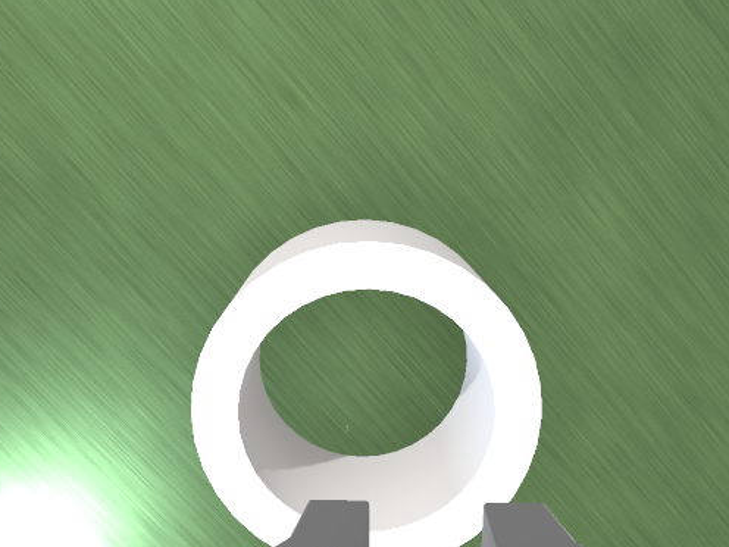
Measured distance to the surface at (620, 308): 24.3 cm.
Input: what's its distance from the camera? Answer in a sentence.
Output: The depth is 24.3 cm.
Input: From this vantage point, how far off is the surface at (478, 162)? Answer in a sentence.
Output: It's 23.1 cm away.
